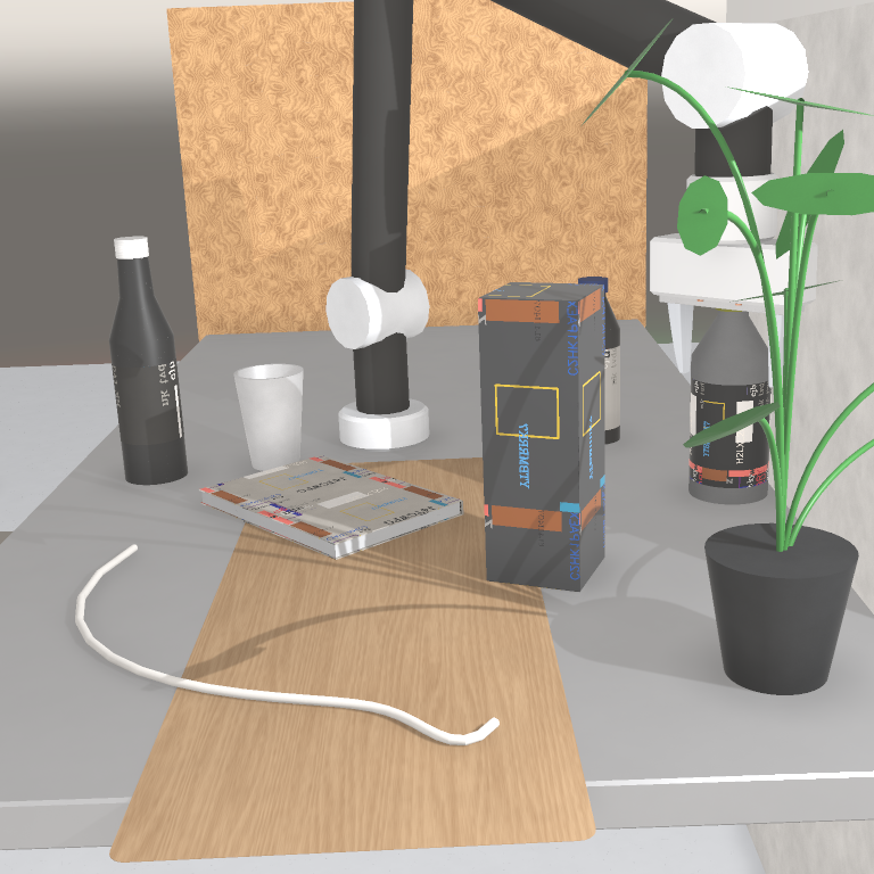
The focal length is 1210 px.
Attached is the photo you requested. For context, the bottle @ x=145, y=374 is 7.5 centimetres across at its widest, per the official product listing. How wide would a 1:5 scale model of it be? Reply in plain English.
That would be 1.5 centimetres.
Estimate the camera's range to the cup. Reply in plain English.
The distance from the camera to the cup is 146.9 centimetres.
